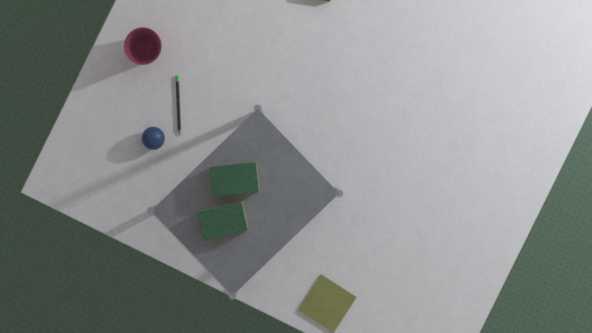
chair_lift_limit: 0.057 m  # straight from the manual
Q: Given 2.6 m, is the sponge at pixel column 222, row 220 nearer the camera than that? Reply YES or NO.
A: NO
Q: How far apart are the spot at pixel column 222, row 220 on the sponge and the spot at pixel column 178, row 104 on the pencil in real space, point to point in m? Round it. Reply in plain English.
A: Straight-line distance, the spot at pixel column 222, row 220 on the sponge to the spot at pixel column 178, row 104 on the pencil: 0.4 m.
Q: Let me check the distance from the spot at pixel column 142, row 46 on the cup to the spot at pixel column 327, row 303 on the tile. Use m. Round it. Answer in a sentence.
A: The spot at pixel column 142, row 46 on the cup and the spot at pixel column 327, row 303 on the tile are 0.8 m apart.
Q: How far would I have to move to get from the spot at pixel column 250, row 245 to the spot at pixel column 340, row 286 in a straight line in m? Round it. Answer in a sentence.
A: The vector from the spot at pixel column 250, row 245 to the spot at pixel column 340, row 286 has a length of 0.4 m.
